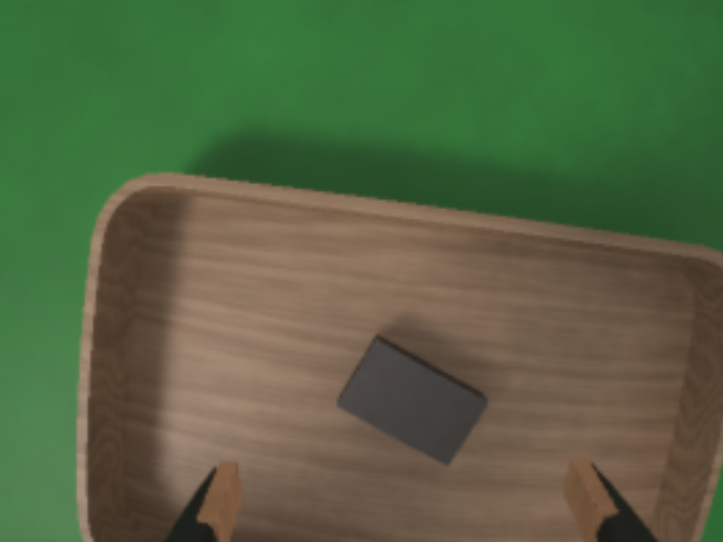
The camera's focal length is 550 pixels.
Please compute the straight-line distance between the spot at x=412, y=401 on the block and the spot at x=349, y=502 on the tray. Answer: Roughly 3 inches
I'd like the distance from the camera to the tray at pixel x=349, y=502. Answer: Roughly 10 inches
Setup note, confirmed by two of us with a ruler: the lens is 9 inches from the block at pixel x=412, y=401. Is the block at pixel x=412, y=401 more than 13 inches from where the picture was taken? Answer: Nope
